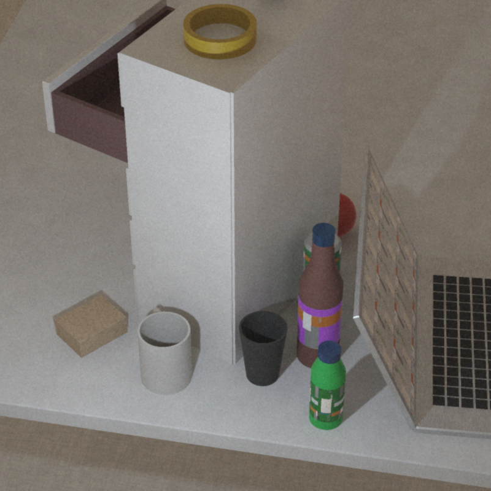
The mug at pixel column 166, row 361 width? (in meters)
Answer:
About 0.07 m.
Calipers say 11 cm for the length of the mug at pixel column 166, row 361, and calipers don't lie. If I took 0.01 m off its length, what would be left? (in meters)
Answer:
That comes to 0.1 m.
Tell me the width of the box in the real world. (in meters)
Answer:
0.09 m wide.
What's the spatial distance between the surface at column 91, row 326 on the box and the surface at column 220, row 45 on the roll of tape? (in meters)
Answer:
0.47 m
